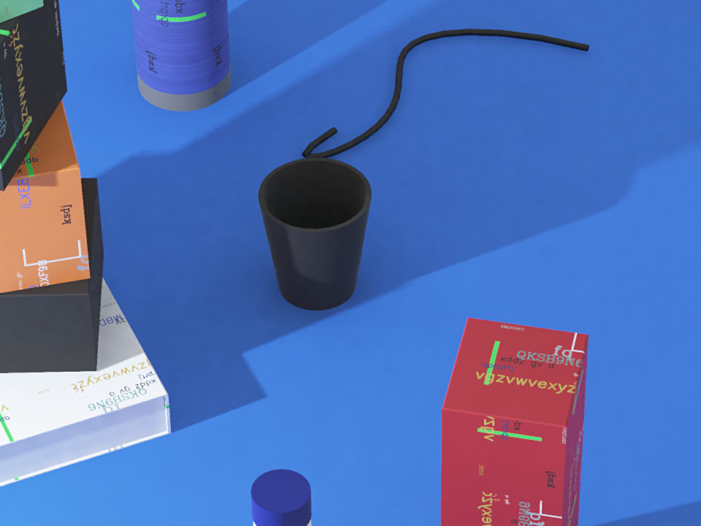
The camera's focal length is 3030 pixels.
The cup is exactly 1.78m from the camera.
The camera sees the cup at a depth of 1.78m.
